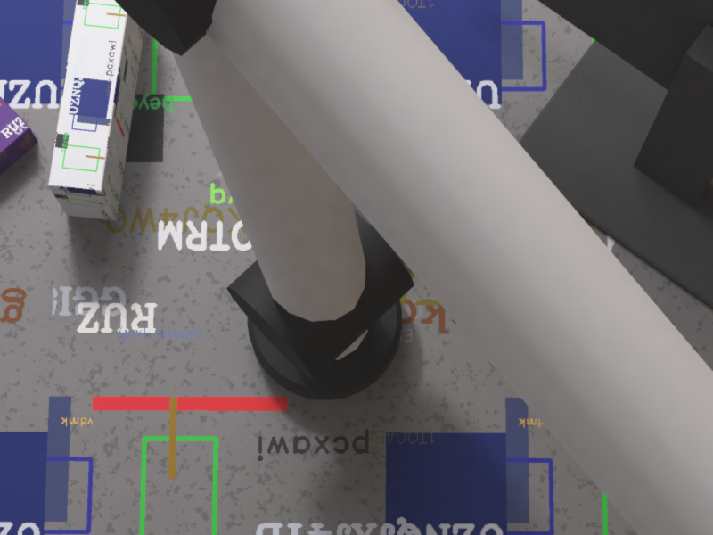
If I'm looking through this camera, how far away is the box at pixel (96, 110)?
1474 mm or so.
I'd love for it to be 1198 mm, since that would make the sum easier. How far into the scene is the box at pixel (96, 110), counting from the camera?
Approximately 1474 mm.
